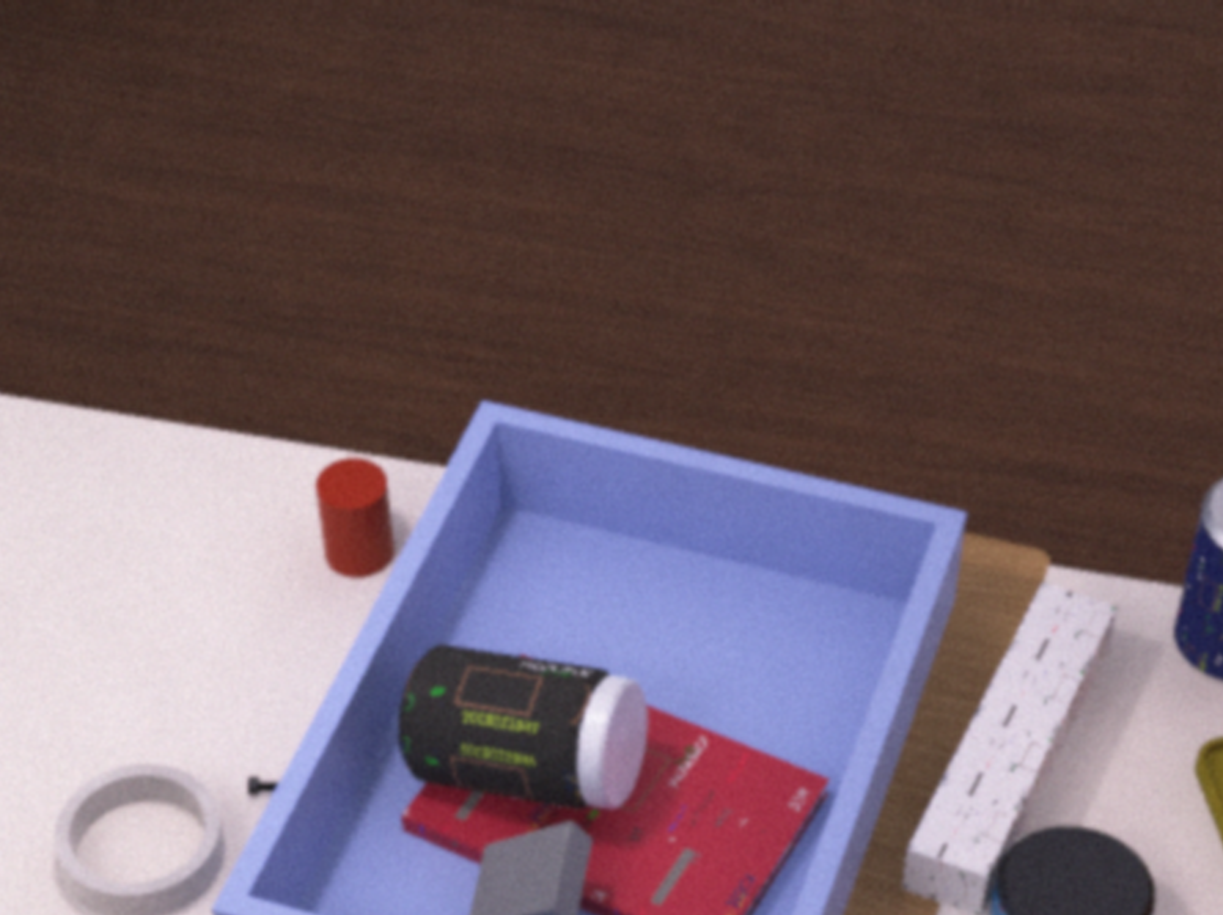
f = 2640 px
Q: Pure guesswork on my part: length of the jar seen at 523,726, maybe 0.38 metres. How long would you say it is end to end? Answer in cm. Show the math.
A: Depth: about 145.5 cm
Endpoints: (403, 706), (641, 747)
Apparent size = sqrt((641 - 403)^2 + (747 - 706)^2) = 242 px
Real size = depth * apparent size / focal length = 145.5 * 242 / 2640 = 13.3 cm
